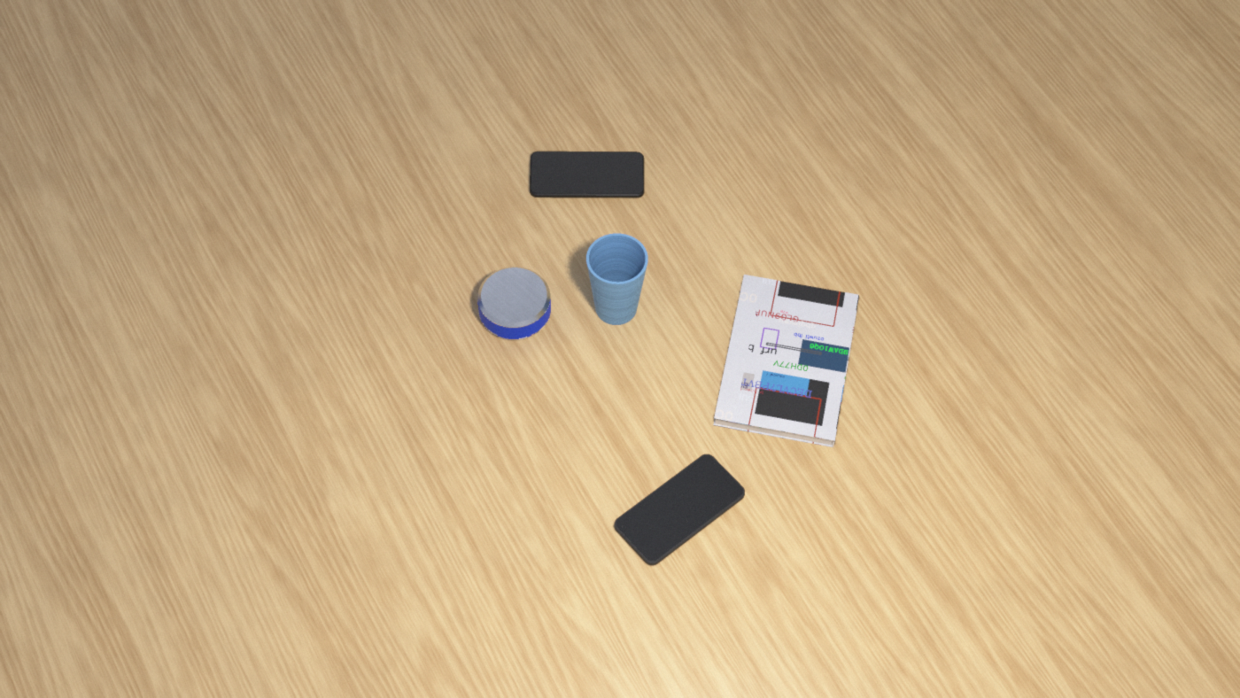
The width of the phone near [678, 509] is 0.07 m.
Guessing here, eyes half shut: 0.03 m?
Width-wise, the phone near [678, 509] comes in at 0.07 m.
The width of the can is 0.08 m.
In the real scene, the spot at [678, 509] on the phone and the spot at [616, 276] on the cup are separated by 0.3 m, point to point.
